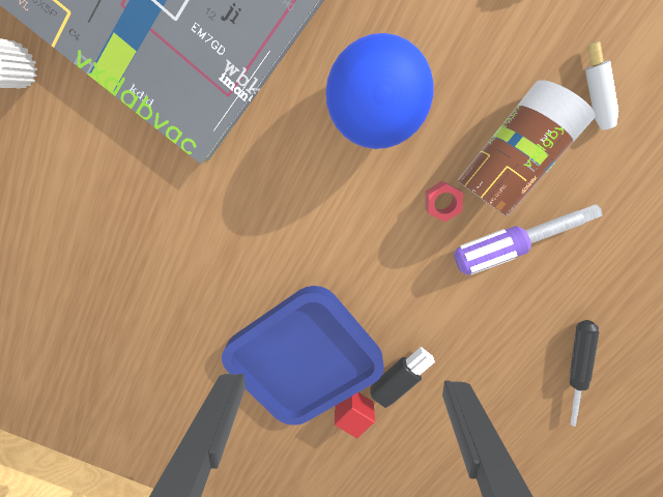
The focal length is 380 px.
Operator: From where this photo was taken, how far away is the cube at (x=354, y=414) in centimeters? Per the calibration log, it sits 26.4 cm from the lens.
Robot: 26.4 cm
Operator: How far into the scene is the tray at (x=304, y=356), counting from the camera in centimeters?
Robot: 26.9 cm
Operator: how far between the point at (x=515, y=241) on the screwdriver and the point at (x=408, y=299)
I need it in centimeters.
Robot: 7.4 cm
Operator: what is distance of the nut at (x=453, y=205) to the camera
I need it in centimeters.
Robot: 22.4 cm
